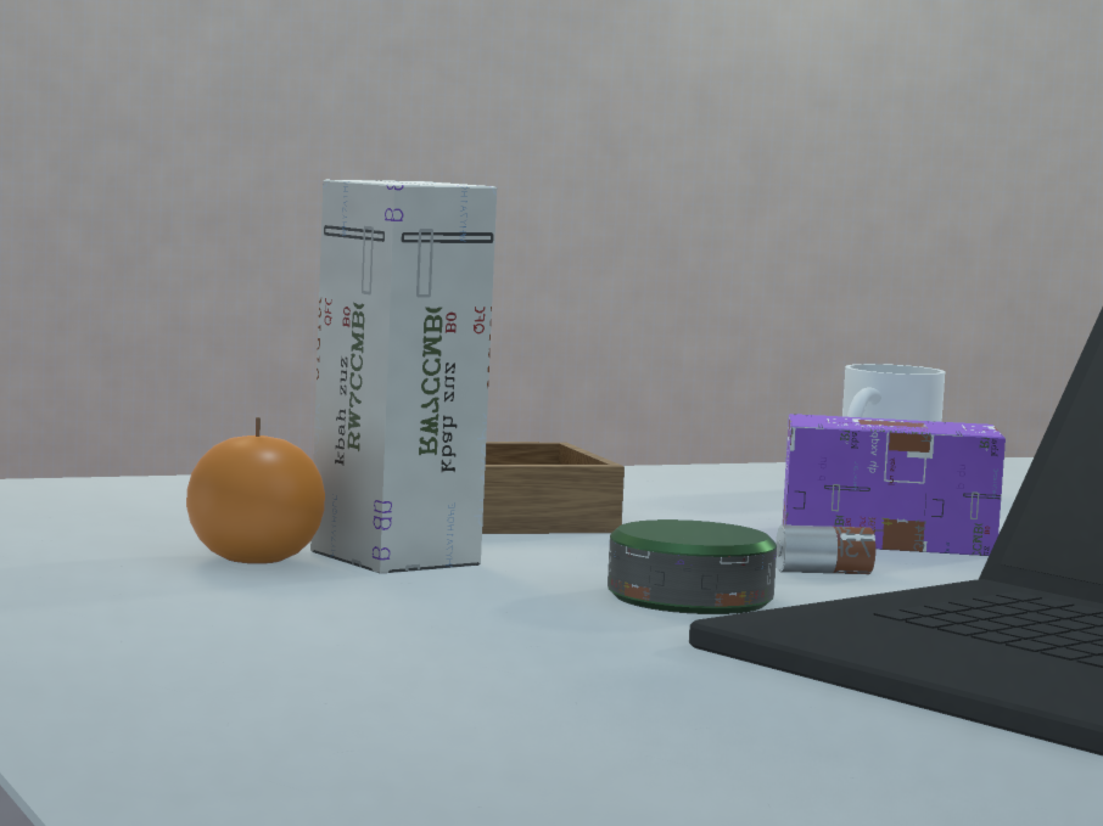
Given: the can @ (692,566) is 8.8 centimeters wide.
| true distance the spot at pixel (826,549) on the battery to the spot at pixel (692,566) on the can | 15.8 centimeters |
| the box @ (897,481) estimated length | 13.1 centimeters |
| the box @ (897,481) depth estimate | 148.6 centimeters |
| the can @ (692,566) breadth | 8.8 centimeters |
